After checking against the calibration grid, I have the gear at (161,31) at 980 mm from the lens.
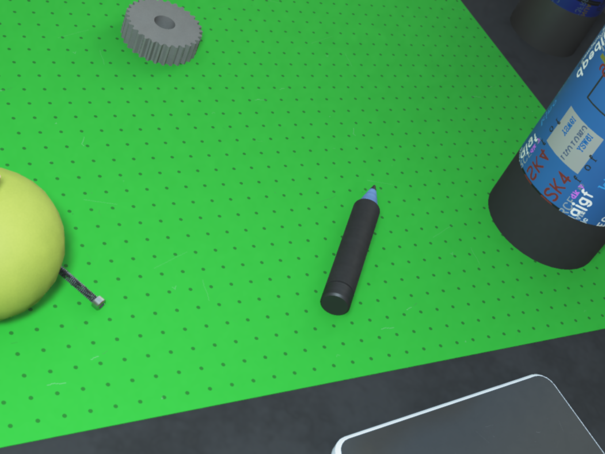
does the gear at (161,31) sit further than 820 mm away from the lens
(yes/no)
Yes
